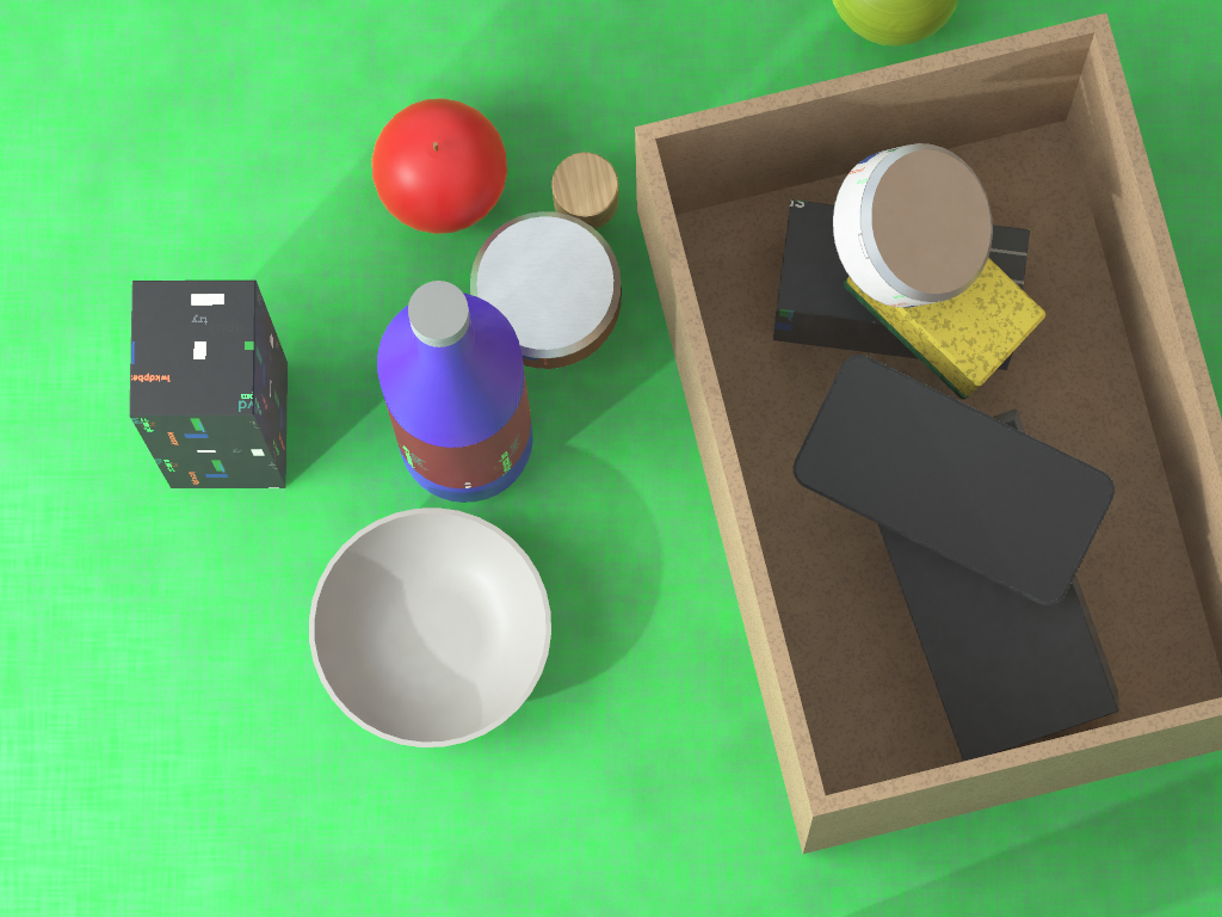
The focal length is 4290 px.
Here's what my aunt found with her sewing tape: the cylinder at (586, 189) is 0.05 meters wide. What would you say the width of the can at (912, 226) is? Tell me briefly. 0.11 meters wide.
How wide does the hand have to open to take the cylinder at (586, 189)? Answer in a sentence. I'll go with the given 0.05 meters.
